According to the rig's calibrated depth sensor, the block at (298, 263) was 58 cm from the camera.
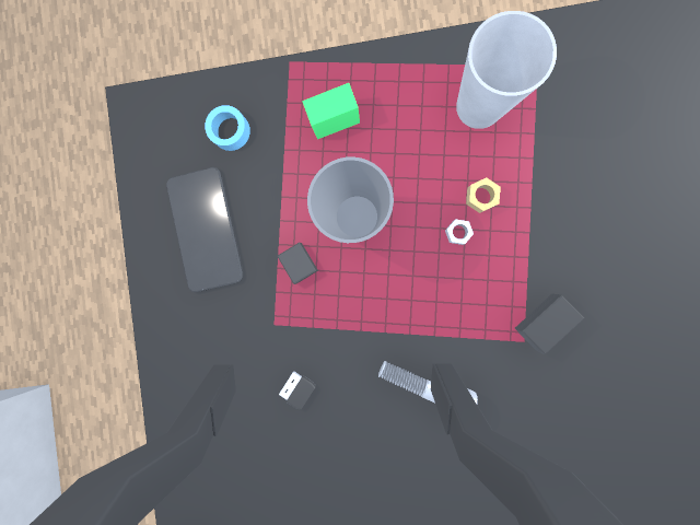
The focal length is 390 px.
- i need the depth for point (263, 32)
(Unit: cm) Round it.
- About 162 cm.
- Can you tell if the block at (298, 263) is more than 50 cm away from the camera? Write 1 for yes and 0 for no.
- 1
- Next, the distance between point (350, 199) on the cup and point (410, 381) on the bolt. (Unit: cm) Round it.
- About 28 cm.
